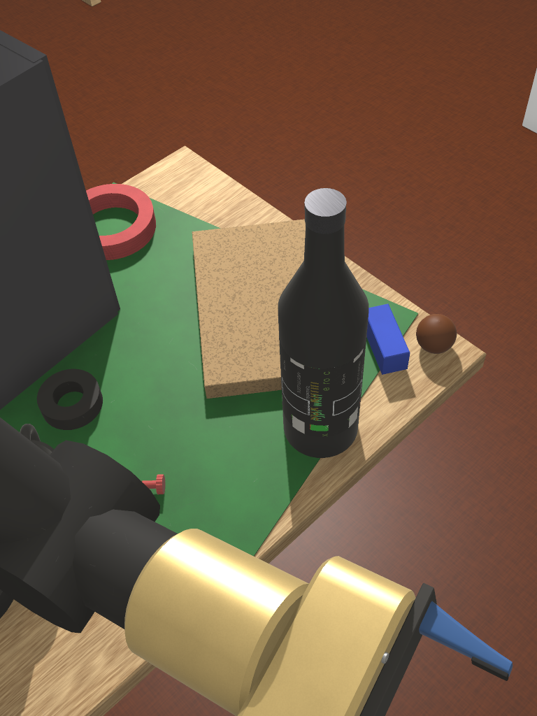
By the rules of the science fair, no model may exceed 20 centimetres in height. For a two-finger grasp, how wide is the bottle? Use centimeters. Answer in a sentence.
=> In reality, the bottle is 7.3 centimetres wide.
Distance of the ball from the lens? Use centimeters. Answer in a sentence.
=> The distance between the lens and the ball is 83.2 centimetres.
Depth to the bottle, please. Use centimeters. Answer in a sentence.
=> Along the camera's viewing axis, the bottle is 63.9 centimetres out.
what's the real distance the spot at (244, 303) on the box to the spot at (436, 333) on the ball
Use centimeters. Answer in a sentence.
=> The 3D distance between the spot at (244, 303) on the box and the spot at (436, 333) on the ball comes to 21.3 centimetres.
